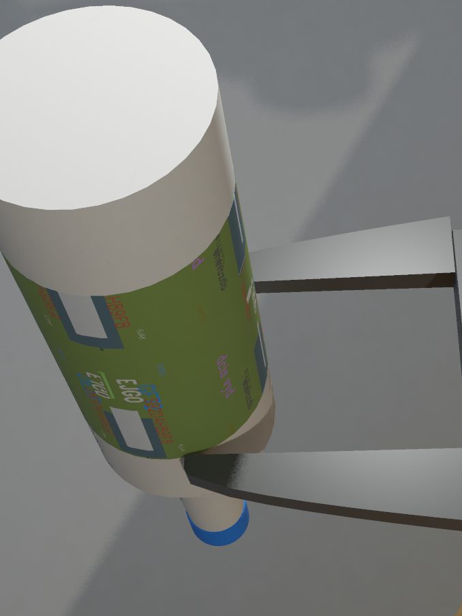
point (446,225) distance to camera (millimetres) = 439
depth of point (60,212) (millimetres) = 279
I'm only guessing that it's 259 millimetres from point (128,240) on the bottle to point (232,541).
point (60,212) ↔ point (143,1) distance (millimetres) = 1428
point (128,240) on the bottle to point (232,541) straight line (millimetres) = 283
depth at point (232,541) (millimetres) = 539
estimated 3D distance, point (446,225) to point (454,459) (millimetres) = 104
